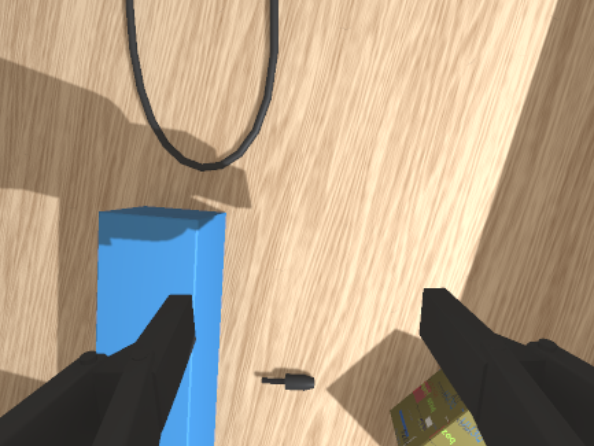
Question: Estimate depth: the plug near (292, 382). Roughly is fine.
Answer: 0.26 m

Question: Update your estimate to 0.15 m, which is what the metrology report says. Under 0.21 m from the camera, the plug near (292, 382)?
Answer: Yes

